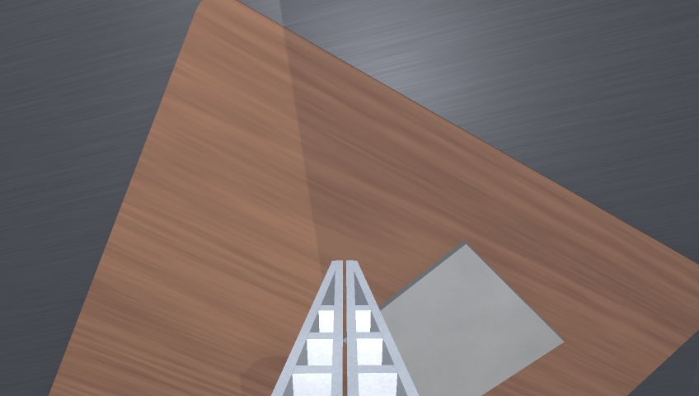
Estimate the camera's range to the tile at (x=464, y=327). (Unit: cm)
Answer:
28.2
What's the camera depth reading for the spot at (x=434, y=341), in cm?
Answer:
28.6
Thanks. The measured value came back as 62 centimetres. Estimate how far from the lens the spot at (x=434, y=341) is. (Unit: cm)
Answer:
62
